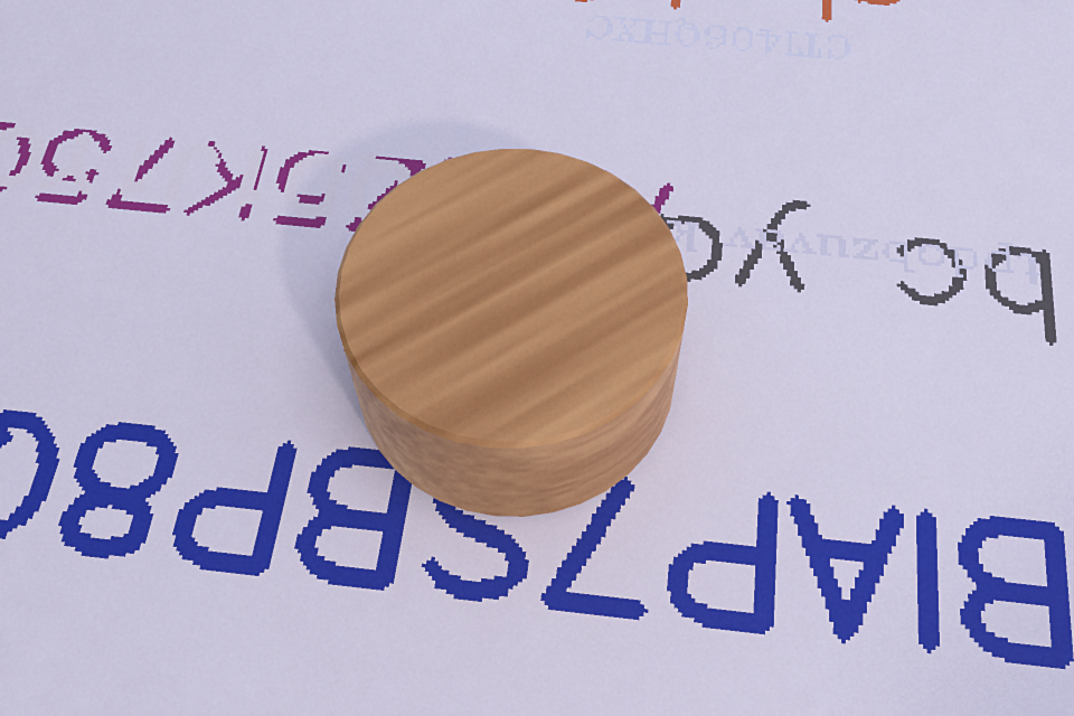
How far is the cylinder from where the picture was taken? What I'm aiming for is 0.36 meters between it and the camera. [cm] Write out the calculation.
Physical size ≈ 5.4 cm
Opposite edges: (335, 302), (678, 359)
Size in pixels = sqrt((678 - 335)^2 + (359 - 302)^2) = 348 px
Focal length ≈ 1310 px
Depth = focal length * physical size / size in pixels = 1310 * 5.4 / 348 = 20.3 cm
